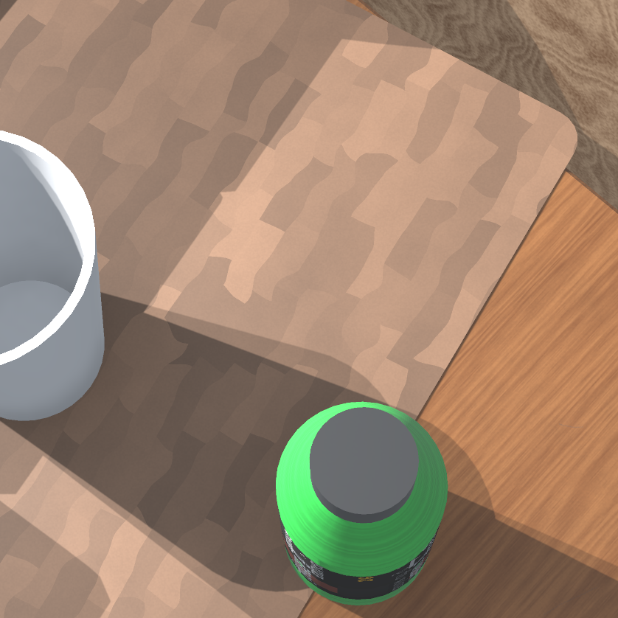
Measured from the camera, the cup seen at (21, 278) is 53.8 cm away.
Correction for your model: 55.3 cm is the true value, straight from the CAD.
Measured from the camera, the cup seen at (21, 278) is 55.3 cm away.
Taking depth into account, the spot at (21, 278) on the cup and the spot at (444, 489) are 18.8 cm apart.
